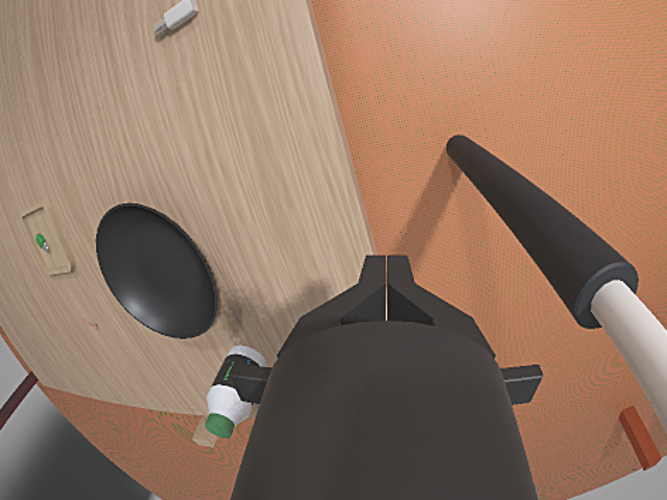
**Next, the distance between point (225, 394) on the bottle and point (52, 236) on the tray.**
about 0.336 meters

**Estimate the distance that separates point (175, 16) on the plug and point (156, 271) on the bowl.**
about 0.265 meters

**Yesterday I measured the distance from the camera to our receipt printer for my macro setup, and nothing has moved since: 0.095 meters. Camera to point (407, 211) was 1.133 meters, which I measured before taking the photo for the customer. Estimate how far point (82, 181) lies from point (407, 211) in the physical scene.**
about 0.997 meters

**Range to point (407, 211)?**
1.133 meters

